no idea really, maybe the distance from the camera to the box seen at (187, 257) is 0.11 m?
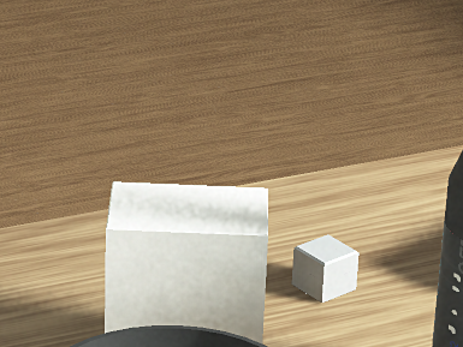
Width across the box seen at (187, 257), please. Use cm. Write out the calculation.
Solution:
Depth ≈ 115.9 cm
Opposite edges: (106, 258), (266, 265)
Apparent span = sqrt((266 - 106)^2 + (265 - 258)^2) = 160 px
Focal length ≈ 2160 px
True span = depth * apparent span / focal length = 115.9 * 160 / 2160 = 8.6 cm
